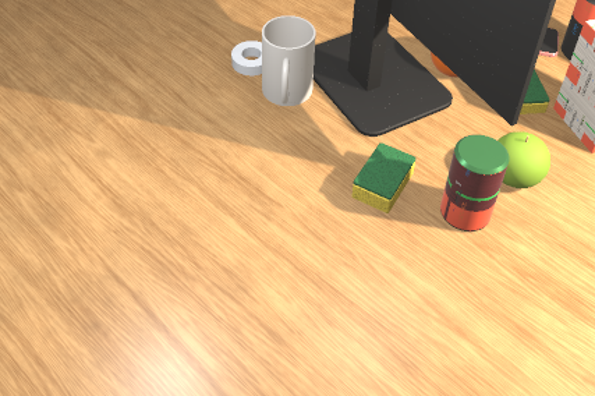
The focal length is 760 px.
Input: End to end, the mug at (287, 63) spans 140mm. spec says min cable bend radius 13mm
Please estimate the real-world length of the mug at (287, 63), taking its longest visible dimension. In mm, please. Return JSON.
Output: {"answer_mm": 140}
